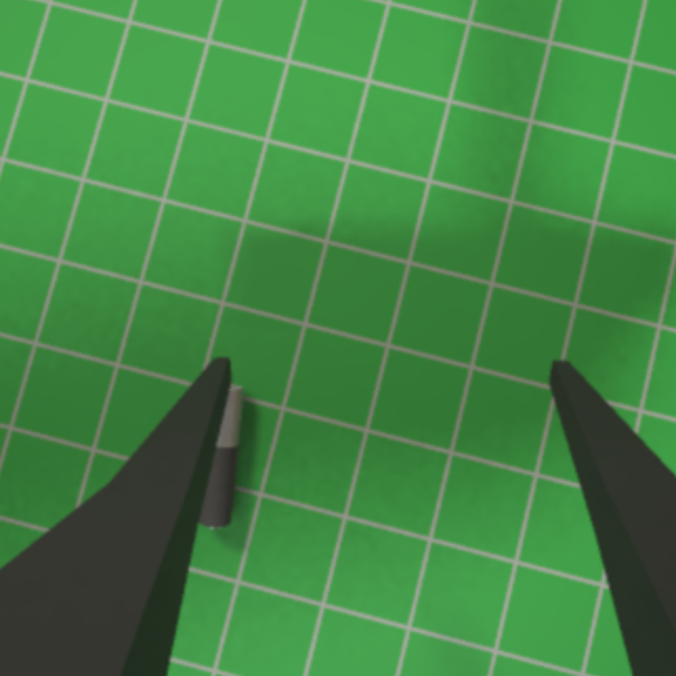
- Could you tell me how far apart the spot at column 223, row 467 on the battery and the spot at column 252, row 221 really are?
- 0.082 m
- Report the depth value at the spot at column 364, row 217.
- 0.231 m
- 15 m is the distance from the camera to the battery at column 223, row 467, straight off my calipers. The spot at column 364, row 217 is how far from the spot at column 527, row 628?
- 0.146 m
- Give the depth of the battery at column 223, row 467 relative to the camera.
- I think there's been a mix-up: it looks like 0.227 m, not 15 m.
